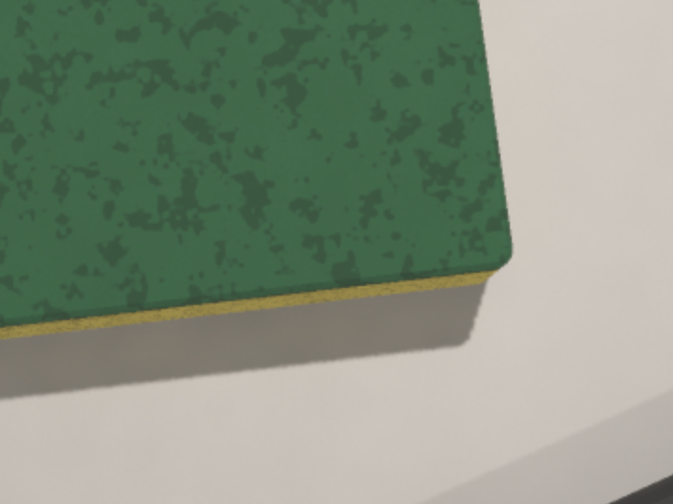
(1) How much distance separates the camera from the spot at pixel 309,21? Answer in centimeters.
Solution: The spot at pixel 309,21 is at a depth of 27.6 centimetres.
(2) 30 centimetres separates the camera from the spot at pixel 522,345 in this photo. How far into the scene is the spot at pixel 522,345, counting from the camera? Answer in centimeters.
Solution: The camera sees the spot at pixel 522,345 at a depth of 30 centimetres.
